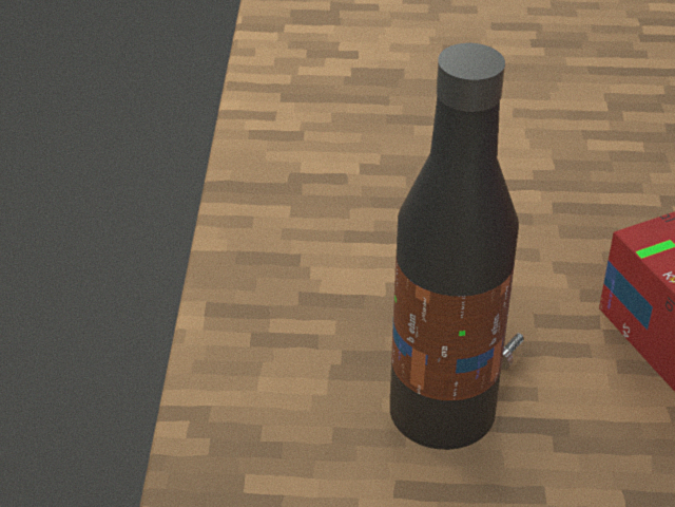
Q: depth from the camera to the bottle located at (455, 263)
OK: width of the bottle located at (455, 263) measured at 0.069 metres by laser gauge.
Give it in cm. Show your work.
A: True size ≈ 6.9 cm (as stated)
Opposite edges: (397, 242), (515, 250)
Apparent size = √((515 − 397)² + (250 − 242)²) = 118 px
Focal length ≈ 1290 px
Depth = focal length × true size ÷ apparent size = 1290 × 6.9 ÷ 118 = 75.4 cm
